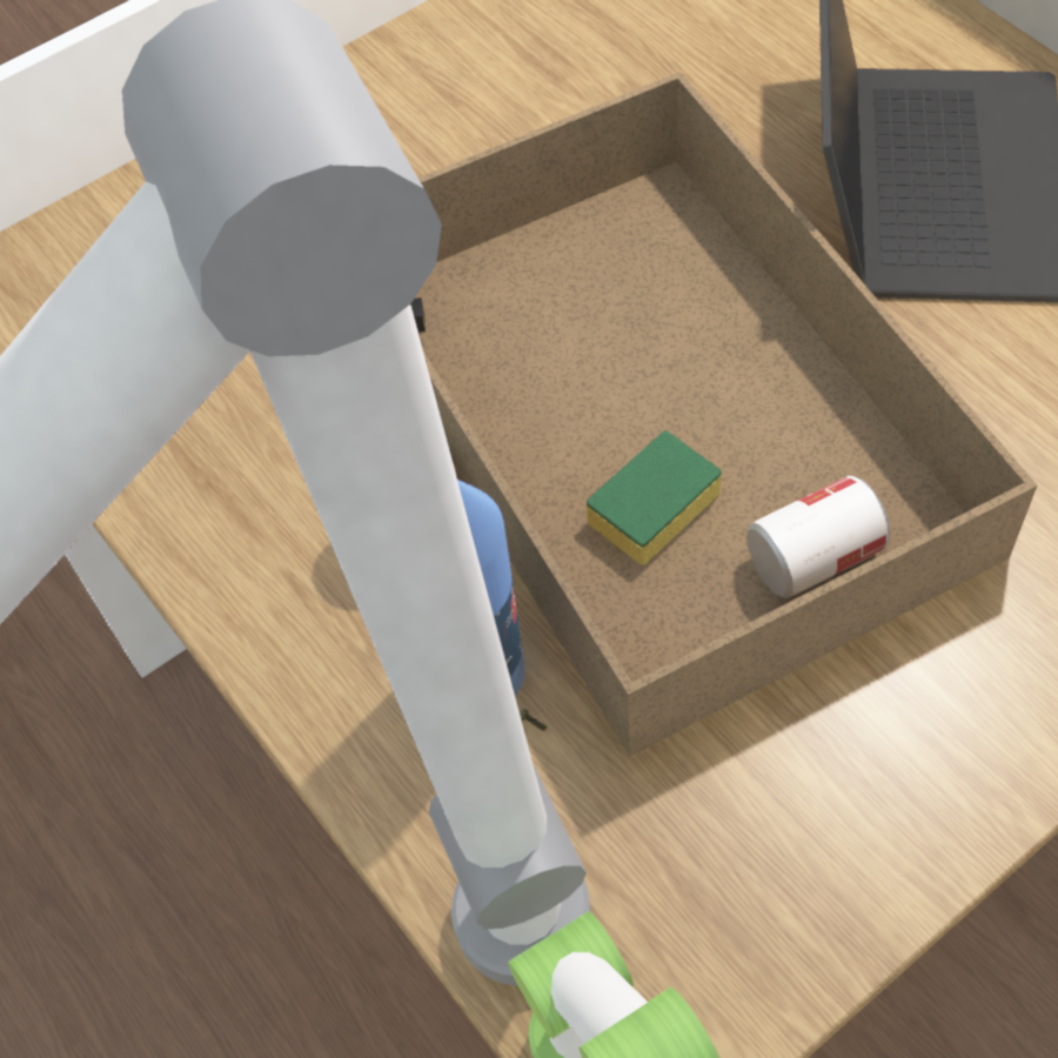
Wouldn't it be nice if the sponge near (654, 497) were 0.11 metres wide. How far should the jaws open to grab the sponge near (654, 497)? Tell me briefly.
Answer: Around 0.08 metres across.
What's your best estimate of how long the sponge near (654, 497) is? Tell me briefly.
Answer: It's about 0.12 metres long.
